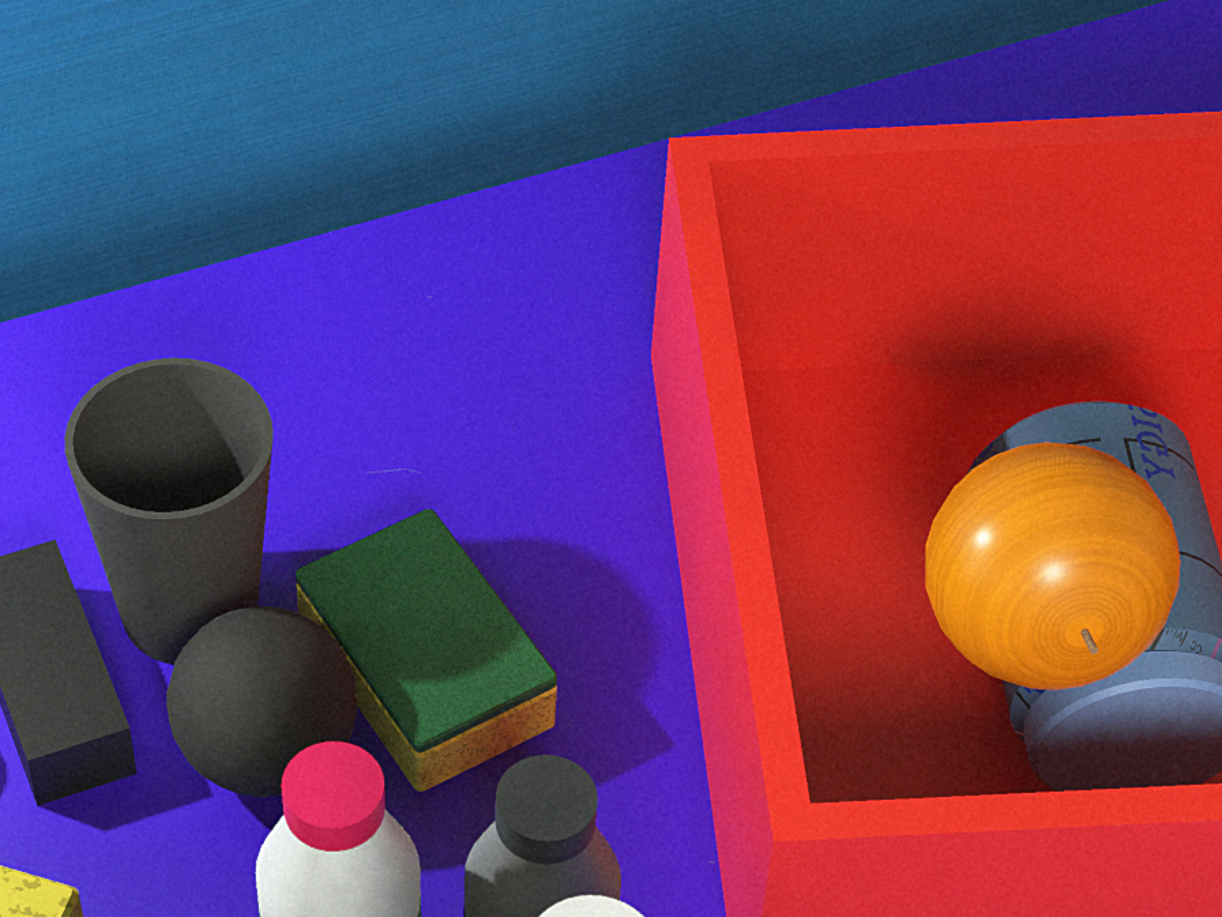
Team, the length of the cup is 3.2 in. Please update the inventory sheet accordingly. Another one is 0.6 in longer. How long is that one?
3.8 in

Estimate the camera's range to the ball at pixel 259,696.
33.7 in

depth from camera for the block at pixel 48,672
35.3 in

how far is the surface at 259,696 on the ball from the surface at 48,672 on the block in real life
3.1 in

